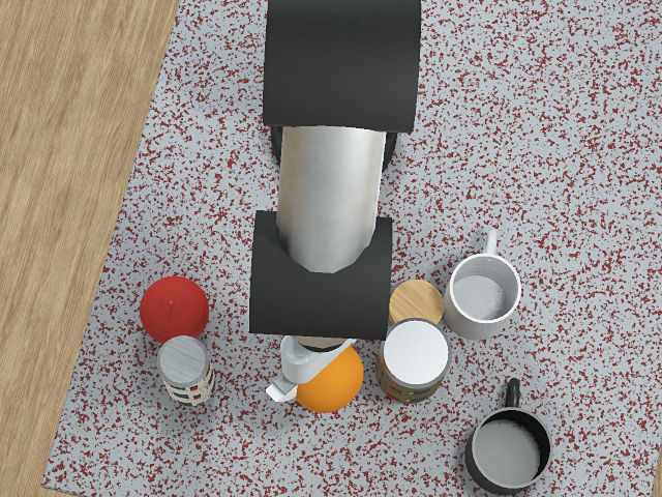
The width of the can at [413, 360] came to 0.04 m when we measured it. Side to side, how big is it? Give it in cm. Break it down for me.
Real size: about 4.0 cm (given)
There's nothing to calculate: the width is 4.0 cm.
